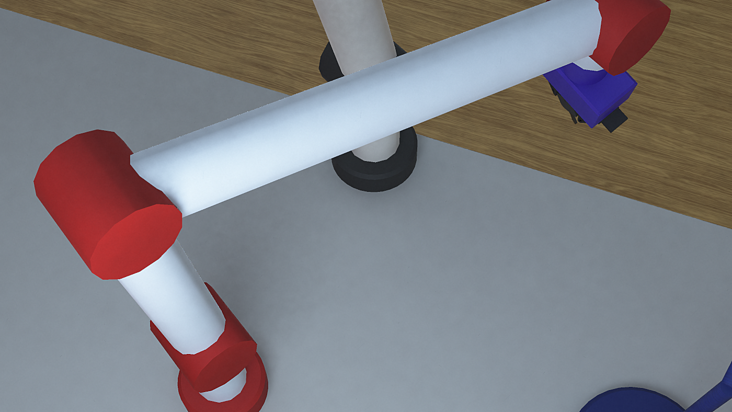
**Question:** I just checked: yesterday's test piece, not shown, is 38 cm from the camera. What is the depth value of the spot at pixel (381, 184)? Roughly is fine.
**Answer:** 106 cm

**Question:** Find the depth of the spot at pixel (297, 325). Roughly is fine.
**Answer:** 100 cm

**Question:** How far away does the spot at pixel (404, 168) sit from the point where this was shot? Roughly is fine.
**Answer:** 106 cm

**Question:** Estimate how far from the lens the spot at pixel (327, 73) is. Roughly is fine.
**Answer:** 96 cm

